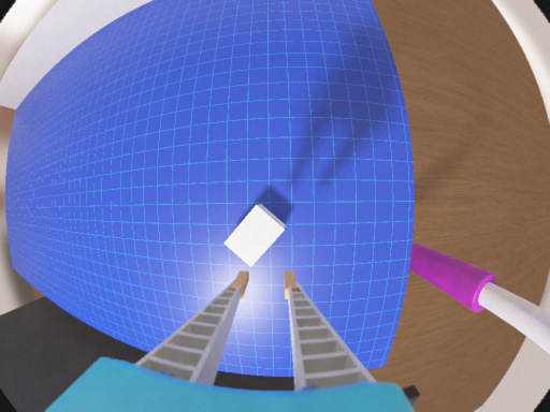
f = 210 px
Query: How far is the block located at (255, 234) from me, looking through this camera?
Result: Approximately 0.239 metres.
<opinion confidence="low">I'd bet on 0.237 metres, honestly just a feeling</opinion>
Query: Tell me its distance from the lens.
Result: The block located at (255, 234) sits about 0.239 metres away.
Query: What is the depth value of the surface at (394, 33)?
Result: Depth: 1.06 metres.
